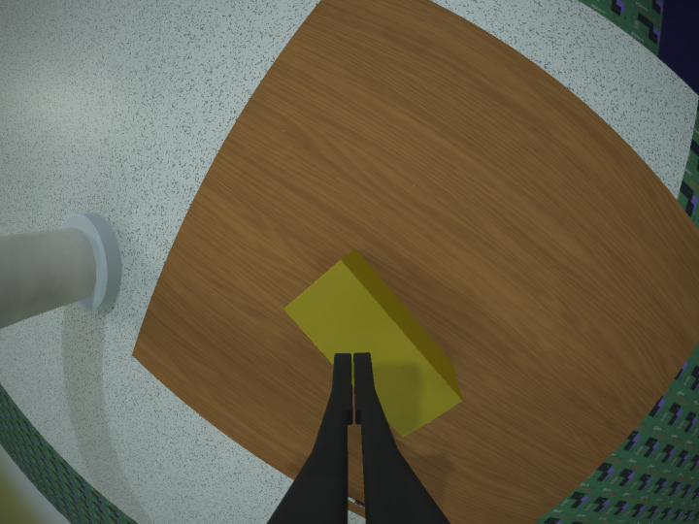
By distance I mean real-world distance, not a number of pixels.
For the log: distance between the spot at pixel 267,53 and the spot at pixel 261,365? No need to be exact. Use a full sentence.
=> The spot at pixel 267,53 and the spot at pixel 261,365 are 9 inches apart.
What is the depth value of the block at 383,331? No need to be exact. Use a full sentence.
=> In camera coordinates, the block at 383,331 has a depth of 6 inches.
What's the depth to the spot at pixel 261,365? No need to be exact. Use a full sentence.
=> Along the camera's viewing axis, the spot at pixel 261,365 is 9 inches out.
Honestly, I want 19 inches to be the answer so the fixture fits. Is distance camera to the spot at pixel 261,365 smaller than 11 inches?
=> yep
